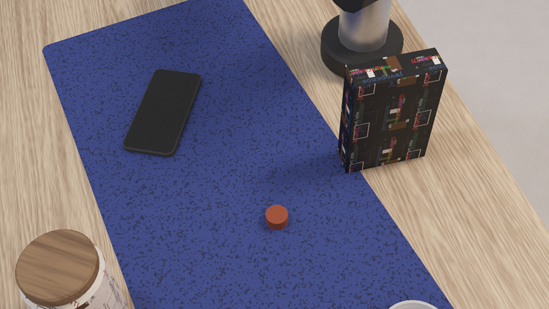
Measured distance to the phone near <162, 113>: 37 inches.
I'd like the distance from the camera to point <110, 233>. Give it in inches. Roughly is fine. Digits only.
33
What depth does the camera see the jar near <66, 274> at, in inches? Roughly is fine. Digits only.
25
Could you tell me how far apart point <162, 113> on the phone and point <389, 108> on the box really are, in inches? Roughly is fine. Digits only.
14
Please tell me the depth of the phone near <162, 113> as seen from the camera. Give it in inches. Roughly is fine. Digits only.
37
